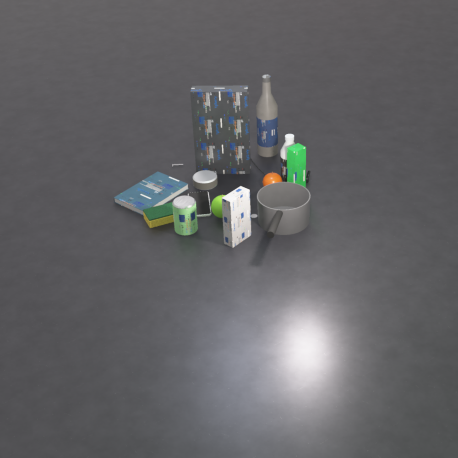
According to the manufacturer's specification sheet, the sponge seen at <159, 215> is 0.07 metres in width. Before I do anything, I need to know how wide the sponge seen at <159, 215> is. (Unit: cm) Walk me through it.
Physical size ≈ 7.0 cm, as given
There's nothing to calculate: the width is 7.0 cm.
